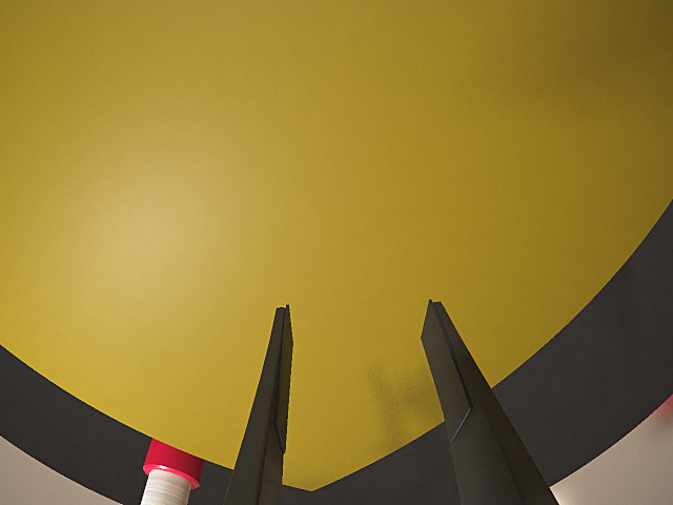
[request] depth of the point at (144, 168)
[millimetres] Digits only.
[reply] 180
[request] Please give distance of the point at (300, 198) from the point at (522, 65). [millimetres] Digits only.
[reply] 162
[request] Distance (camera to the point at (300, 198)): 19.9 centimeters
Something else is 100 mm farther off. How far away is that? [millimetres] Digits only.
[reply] 299
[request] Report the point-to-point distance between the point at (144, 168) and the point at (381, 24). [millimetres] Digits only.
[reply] 165
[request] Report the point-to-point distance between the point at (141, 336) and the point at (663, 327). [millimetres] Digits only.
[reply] 2572
